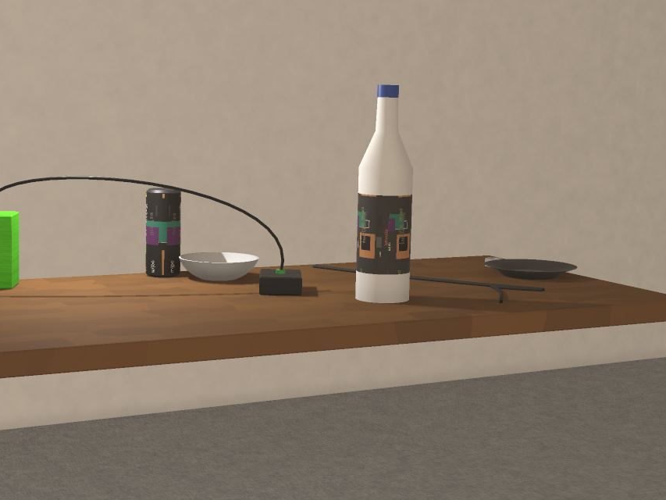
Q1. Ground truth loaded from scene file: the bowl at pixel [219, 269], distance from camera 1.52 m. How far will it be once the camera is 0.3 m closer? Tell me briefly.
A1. It works out to 1.22 m.

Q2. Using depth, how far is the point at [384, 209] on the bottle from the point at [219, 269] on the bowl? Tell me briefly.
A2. I get 0.22 m.

